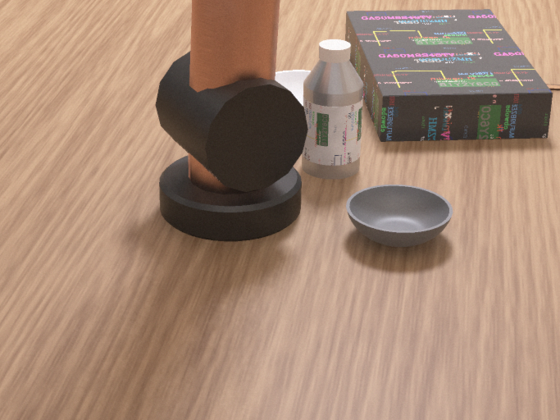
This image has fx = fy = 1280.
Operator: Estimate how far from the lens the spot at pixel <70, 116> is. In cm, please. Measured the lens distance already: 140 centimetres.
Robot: 140 centimetres
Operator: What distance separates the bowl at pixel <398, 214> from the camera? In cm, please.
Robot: approx. 119 centimetres
